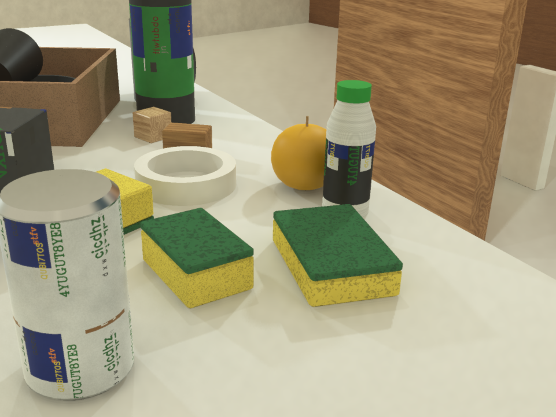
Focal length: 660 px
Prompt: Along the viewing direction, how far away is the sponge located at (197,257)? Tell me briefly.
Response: Estimated at 46.8 cm.

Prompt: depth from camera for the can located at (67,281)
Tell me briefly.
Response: 34.4 cm, roughly.

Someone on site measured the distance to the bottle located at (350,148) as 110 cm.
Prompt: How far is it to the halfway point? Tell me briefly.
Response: Going by the figure you gave, it's 55 cm.

